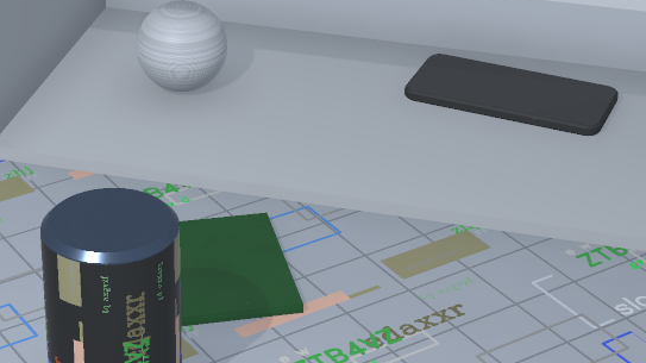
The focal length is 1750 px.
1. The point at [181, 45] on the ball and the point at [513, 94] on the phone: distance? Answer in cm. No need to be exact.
24 cm.
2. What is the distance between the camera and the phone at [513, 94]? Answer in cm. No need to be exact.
127 cm.
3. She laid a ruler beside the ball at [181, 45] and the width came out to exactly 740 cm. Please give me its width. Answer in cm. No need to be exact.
About 6 cm, going by the photo. Is 740 cm a typo?
